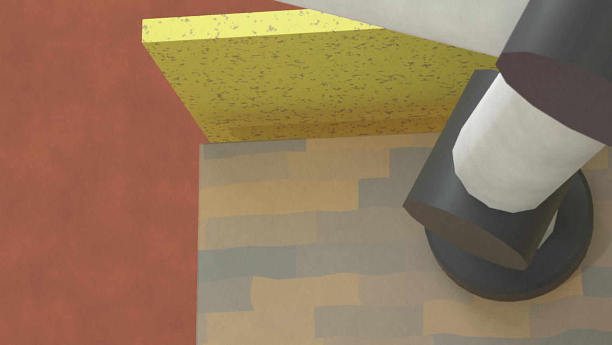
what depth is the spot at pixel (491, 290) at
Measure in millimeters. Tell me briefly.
I'd estimate 1494 mm.
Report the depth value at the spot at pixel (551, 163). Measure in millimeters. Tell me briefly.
It's 1158 mm away.
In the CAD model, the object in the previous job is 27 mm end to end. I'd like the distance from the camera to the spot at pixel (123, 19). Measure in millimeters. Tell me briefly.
Somewhere near 2465 mm.
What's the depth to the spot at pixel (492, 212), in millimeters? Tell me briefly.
Roughly 1340 mm.
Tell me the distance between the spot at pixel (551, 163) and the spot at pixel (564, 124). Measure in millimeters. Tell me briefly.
My estimate is 167 mm.
